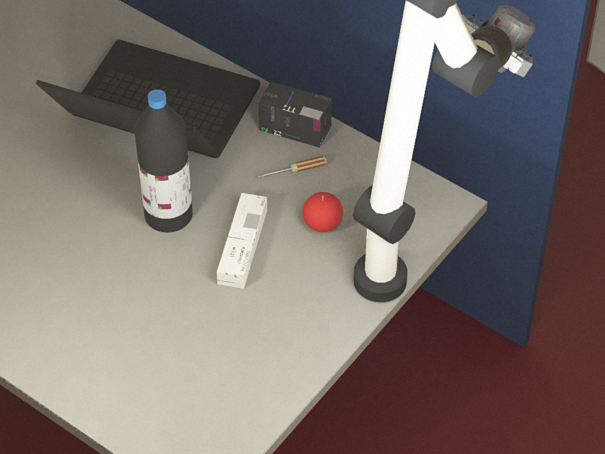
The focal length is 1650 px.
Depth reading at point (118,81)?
About 3.21 m.
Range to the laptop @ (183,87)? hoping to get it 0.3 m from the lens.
About 3.2 m.
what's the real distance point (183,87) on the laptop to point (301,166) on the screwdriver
About 0.31 m.
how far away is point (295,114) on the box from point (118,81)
About 0.38 m.
